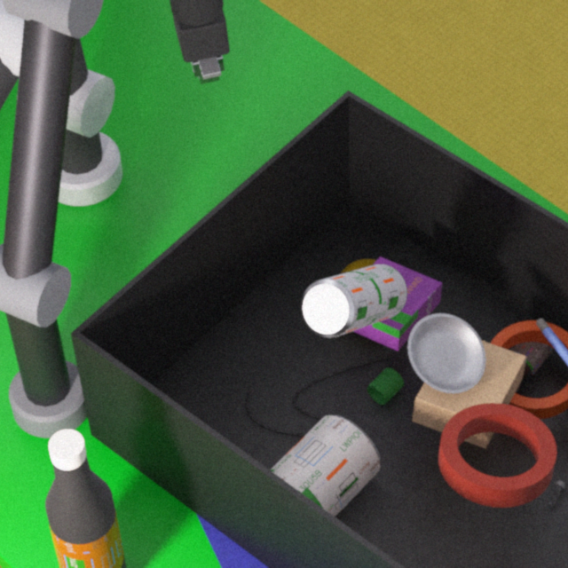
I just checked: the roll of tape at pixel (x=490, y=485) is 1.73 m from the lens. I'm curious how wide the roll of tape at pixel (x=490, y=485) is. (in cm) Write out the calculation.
Distance ≈ 173.0 cm (your figure)
Edge pixels: (441, 444), (554, 466)
Span in the image = √((554 - 441)² + (466 - 444)²) = 115 px
Focal length ≈ 1930 px
Actual span = distance · span in the image / focal length = 173.0 · 115 / 1930 = 10.3 cm
